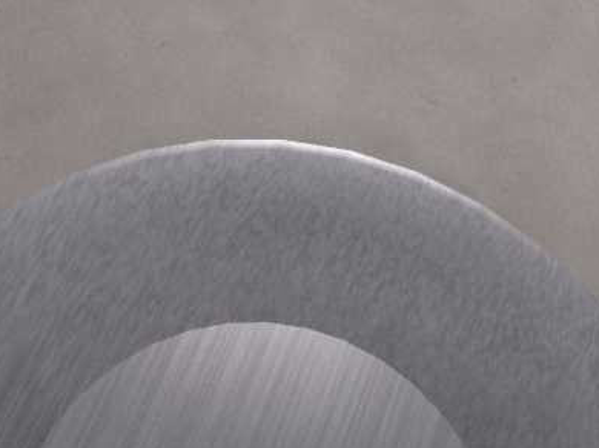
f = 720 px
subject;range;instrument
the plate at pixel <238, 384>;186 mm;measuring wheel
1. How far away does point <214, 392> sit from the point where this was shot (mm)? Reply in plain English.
184 mm.
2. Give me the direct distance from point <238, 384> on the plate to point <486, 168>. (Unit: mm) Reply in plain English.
It comes to 102 mm.
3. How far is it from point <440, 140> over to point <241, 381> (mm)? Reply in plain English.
Straight line: 98 mm.
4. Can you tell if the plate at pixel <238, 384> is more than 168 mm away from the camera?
Yes.
